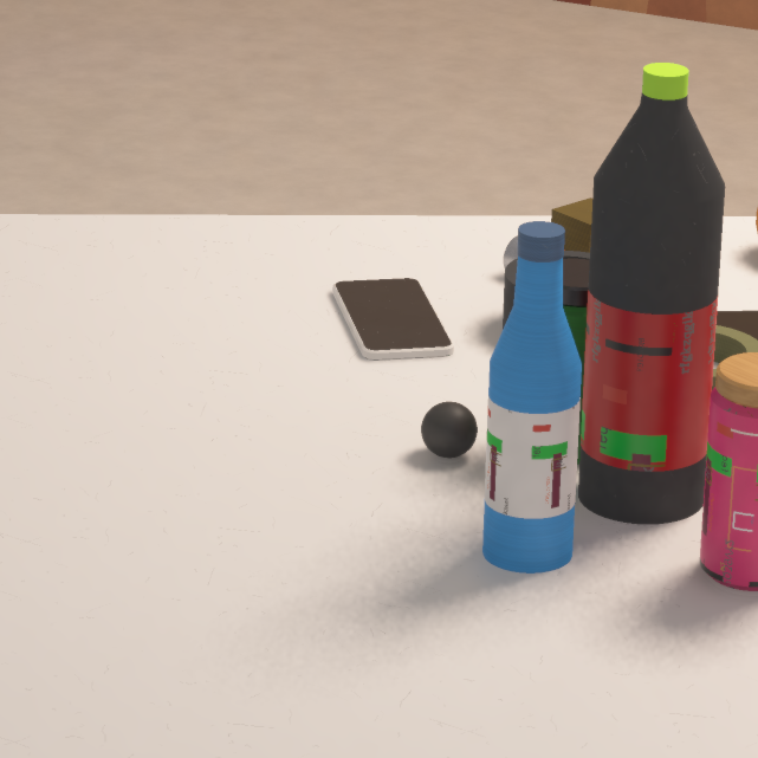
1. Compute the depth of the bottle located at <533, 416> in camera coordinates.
7.1 feet or so.
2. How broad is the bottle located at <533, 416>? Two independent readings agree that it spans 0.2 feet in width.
0.2 feet, as you mentioned.
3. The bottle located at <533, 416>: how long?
0.8 feet end to end.
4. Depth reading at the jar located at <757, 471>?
It's 7.3 feet away.
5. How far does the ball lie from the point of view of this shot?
That's 8 feet.
